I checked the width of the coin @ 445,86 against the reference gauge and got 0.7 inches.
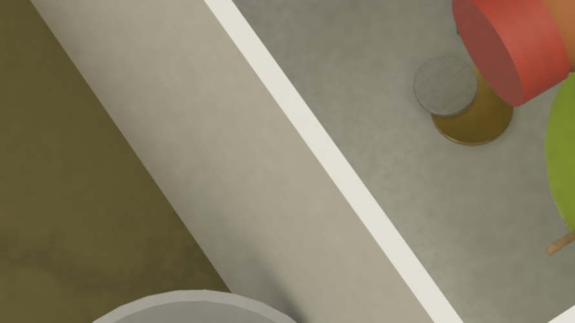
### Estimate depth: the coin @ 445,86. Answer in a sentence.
The camera is 34.2 inches from the coin @ 445,86.

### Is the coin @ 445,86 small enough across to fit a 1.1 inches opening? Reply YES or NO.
YES

